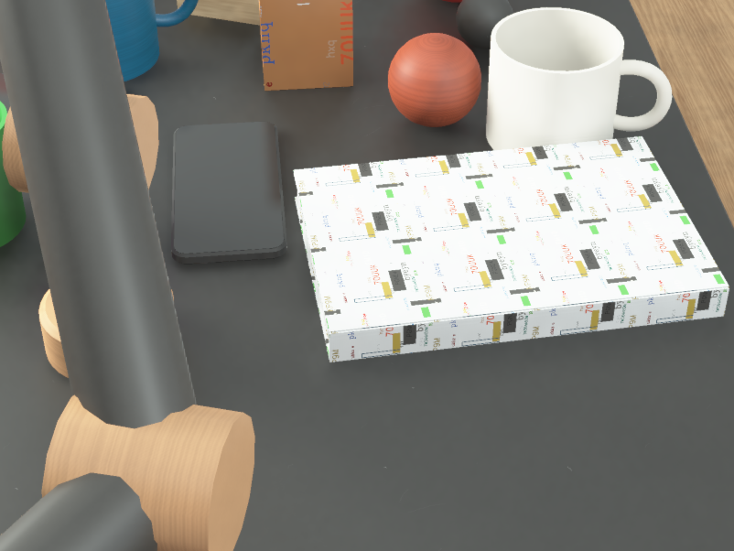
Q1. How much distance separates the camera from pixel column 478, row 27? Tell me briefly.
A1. About 108cm.

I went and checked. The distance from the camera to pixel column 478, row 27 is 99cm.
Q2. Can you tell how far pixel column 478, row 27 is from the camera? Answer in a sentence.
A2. No need to estimate: it's 99cm.

